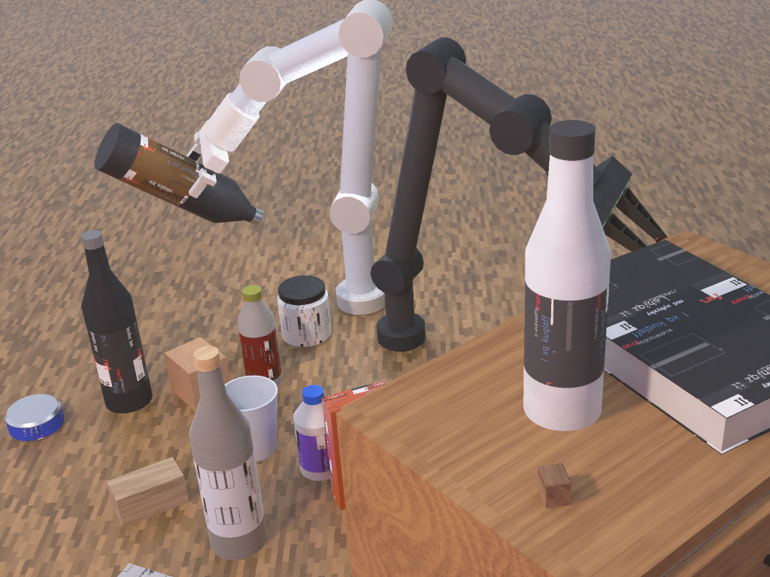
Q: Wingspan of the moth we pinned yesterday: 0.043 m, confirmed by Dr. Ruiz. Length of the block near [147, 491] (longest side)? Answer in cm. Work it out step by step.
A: Depth ≈ 139.7 cm
Edge pixels: (113, 505), (183, 477)
Apparent span = √((183 - 113)² + (505 - 477)²) = 75 px
Focal length ≈ 1020 px
True span = depth · apparent span / focal length = 139.7 · 75 / 1020 = 10.3 cm
